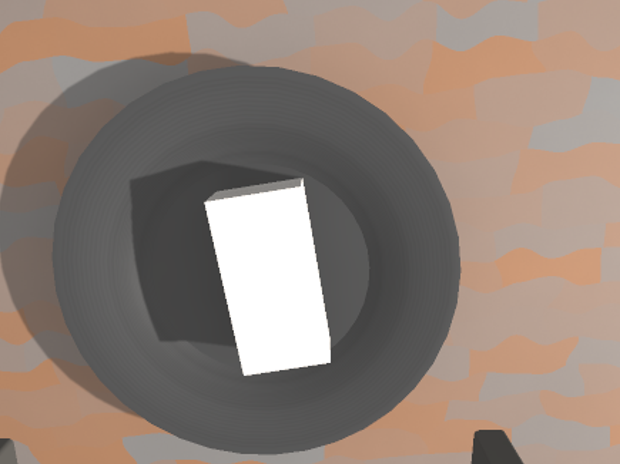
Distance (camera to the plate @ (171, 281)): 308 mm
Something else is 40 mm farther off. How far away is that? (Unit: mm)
Going by the figure you gave, it's 348 mm.

